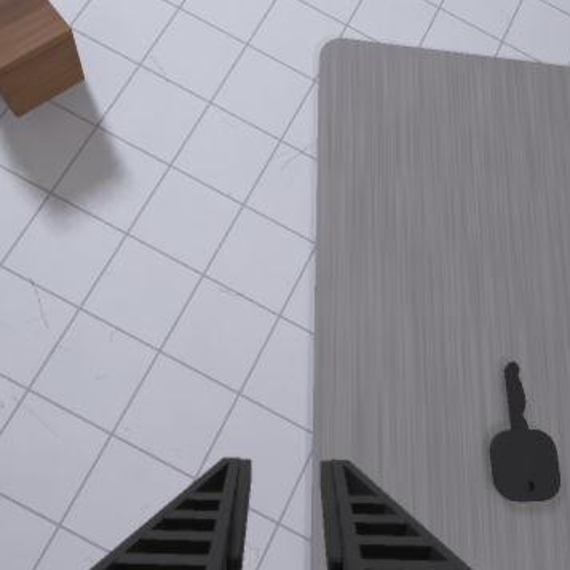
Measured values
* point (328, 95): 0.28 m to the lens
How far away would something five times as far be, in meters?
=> 1.4 m
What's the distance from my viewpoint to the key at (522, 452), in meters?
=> 0.25 m
